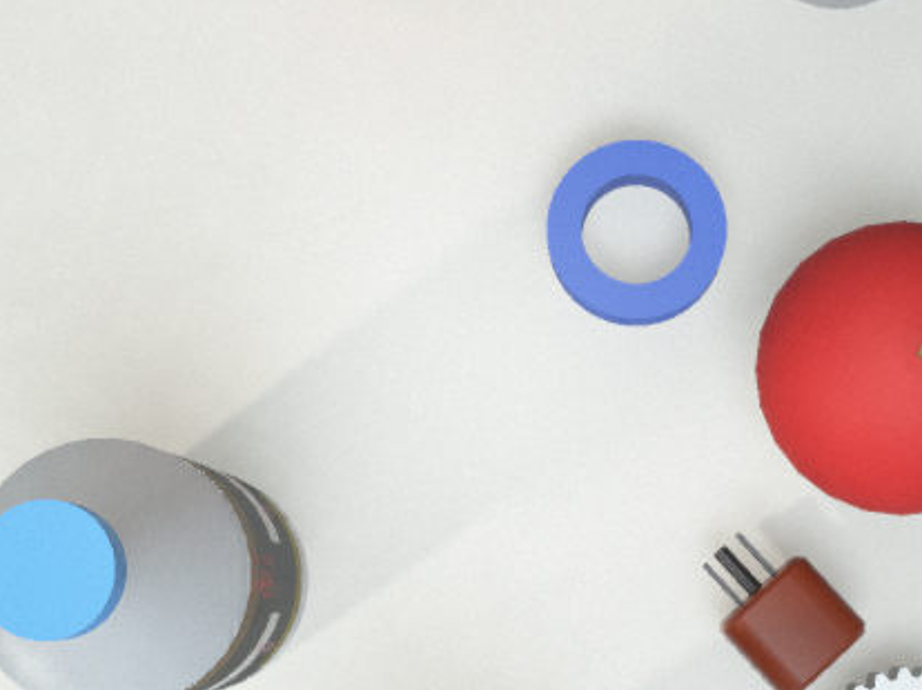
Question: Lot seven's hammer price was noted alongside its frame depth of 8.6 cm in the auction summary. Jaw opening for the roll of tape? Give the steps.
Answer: Depth ≈ 70.5 cm
Opposite edges: (546, 233), (724, 233)
Size in the image = 724 - 546 = 178 px
Focal length ≈ 2450 px
Physical size = depth · size in the image / focal length = 70.5 · 178 / 2450 = 5.1 cm
